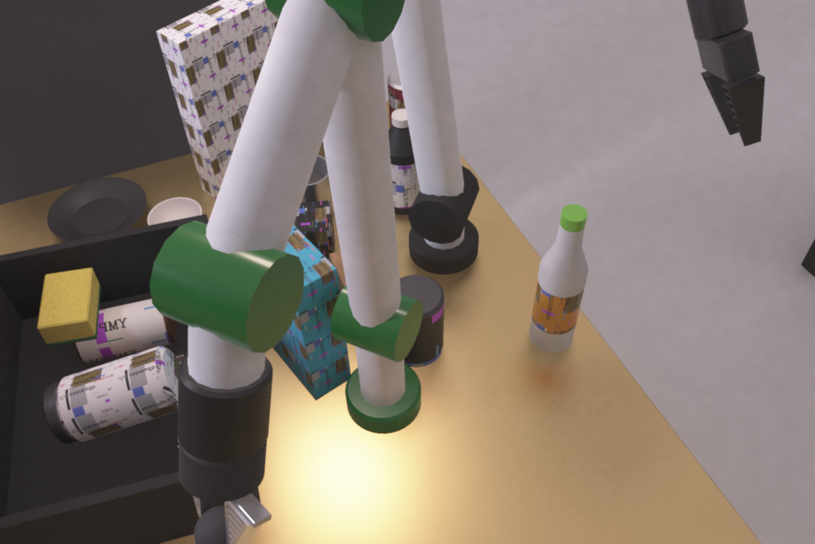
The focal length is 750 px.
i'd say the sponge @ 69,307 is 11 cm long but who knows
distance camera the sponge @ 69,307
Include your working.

True size ≈ 9.9 cm
Opposite edges: (66, 343), (72, 270)
Size in the image = √((72 − 66)² + (343 − 270)²) = 73 px
Depth = focal length × true size / size in the image = 750 × 9.9 / 73 = 101.7 cm
